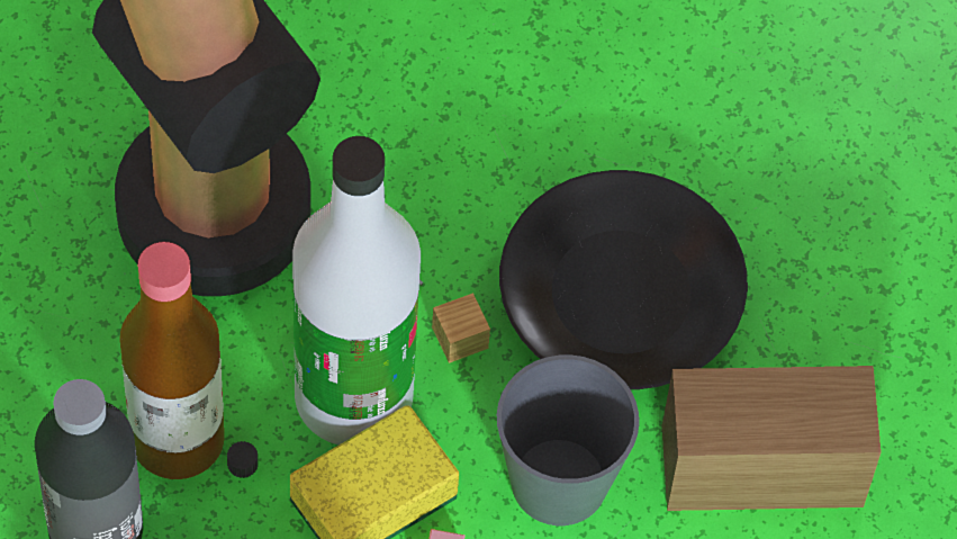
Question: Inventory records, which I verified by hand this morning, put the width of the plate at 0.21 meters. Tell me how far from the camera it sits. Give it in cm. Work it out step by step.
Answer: Physical size = 21.0 cm (given)
Edge pixels: (508, 235), (741, 316)
Apparent size = √((741 - 508)² + (316 - 235)²) = 247 px
Focal length ≈ 3770 px
Distance = focal length × physical size / apparent size = 3770 × 21.0 / 247 = 320.5 cm
